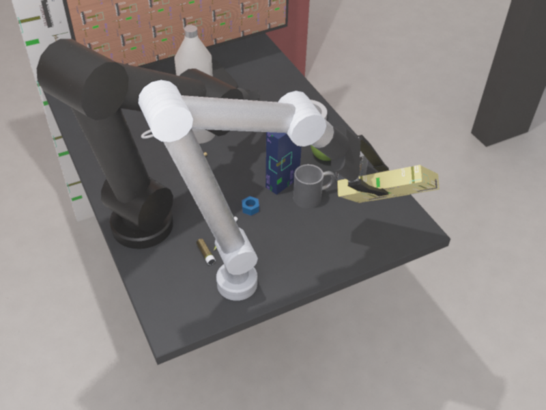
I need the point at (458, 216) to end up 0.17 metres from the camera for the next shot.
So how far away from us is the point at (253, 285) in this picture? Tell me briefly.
Somewhere near 1.336 metres.
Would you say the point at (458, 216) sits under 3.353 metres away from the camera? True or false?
true
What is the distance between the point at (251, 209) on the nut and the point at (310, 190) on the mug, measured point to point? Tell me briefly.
Straight line: 0.143 metres.
